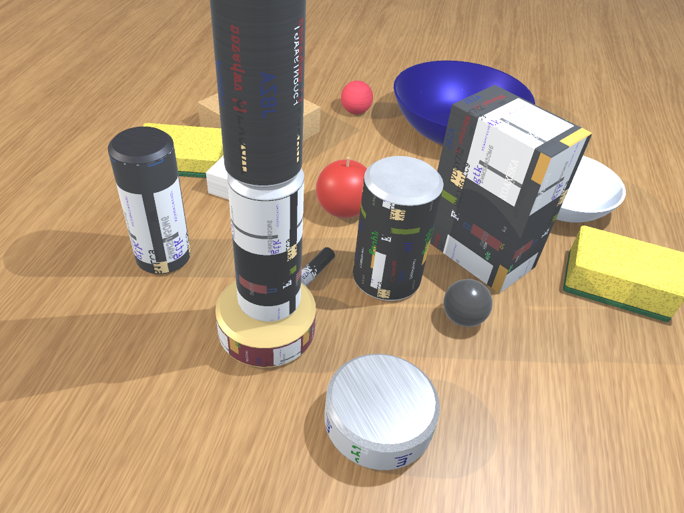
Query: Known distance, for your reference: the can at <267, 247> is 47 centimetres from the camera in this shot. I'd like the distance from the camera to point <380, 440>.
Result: Depth: 46.1 centimetres.
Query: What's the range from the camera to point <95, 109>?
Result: The camera is 85.8 centimetres from point <95, 109>.
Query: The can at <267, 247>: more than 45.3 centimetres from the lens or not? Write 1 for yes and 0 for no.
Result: 1
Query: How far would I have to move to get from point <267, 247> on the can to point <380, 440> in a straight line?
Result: I get 17.8 centimetres.
